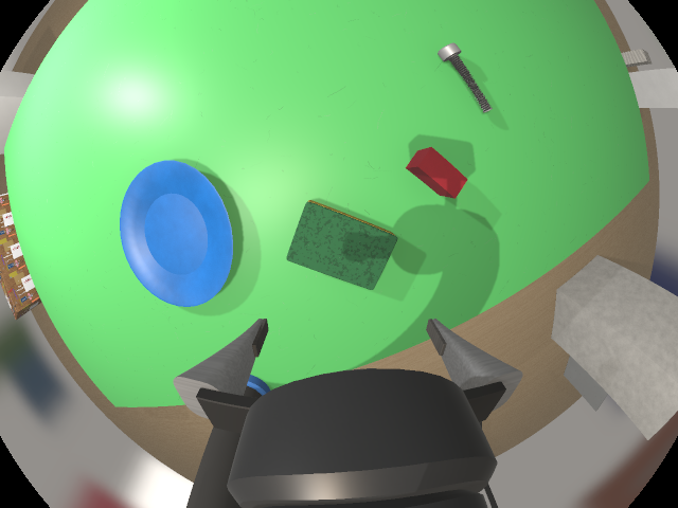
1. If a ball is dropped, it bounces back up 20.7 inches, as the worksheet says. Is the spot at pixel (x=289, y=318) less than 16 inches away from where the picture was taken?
yes
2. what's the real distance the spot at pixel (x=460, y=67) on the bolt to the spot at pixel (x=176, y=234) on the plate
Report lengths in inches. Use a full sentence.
The segment joining the spot at pixel (x=460, y=67) on the bolt and the spot at pixel (x=176, y=234) on the plate has a length of 17.3 inches.
